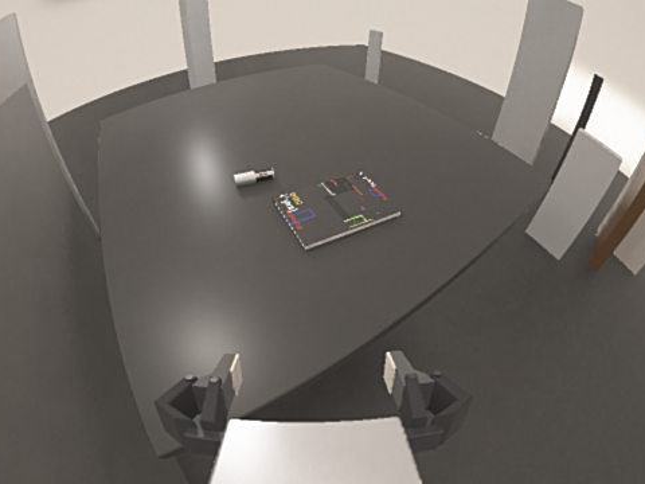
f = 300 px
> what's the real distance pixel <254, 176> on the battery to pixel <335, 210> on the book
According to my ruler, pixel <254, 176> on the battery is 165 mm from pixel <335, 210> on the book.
165 mm
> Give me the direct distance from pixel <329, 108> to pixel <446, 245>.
Approx. 563 mm
